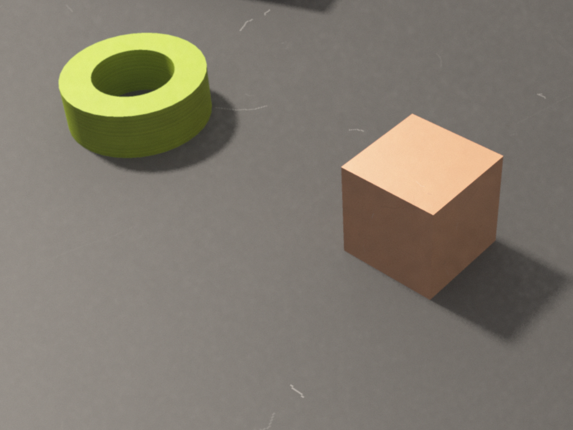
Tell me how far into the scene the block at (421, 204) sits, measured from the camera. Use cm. Approximately 31.6 cm.
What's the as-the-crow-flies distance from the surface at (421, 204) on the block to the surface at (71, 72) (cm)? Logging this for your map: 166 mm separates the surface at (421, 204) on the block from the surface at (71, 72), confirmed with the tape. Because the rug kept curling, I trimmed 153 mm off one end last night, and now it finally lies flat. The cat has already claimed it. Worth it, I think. 16.6 cm.
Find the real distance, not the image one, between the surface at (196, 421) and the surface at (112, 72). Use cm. Approximately 17.3 cm.
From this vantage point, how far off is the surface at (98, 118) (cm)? Approximately 39.8 cm.
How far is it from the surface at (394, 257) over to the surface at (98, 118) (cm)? Approximately 12.8 cm.
